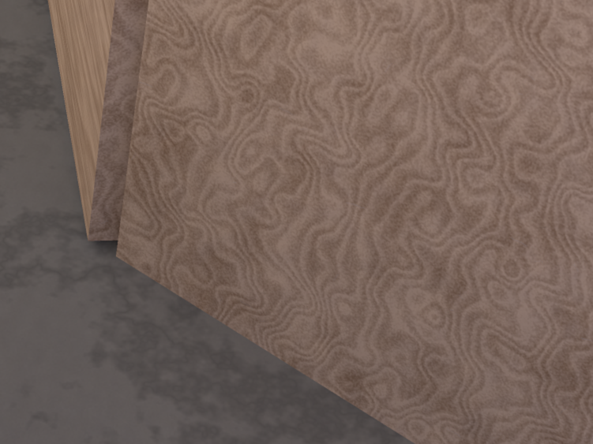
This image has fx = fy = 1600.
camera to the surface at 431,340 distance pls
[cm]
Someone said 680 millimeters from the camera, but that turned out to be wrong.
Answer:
About 51.7 centimetres
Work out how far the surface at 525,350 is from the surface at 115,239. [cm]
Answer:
About 17.2 centimetres
